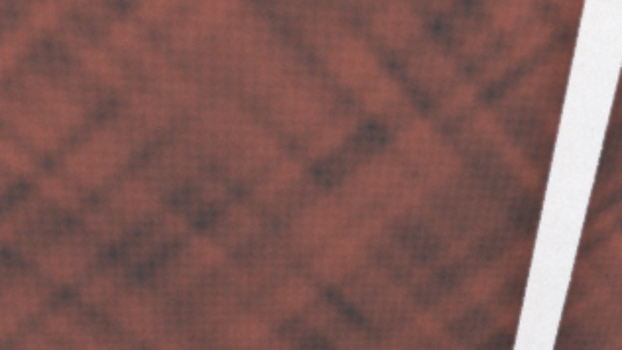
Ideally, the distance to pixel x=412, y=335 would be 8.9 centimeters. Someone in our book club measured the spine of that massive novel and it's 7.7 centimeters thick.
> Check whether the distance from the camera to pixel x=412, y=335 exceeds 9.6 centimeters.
yes
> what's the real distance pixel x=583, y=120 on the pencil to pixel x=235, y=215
5.2 centimeters
